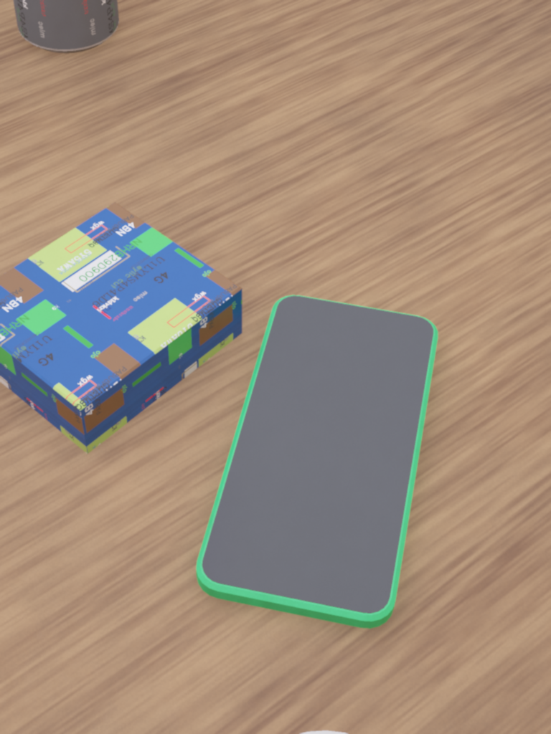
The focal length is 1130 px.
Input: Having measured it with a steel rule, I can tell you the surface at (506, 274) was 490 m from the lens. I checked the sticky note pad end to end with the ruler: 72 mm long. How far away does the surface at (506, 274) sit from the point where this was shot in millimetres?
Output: It looks closer to 486 mm, so I'd double-check that 490 m.
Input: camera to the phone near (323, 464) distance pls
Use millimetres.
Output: Approx. 408 mm
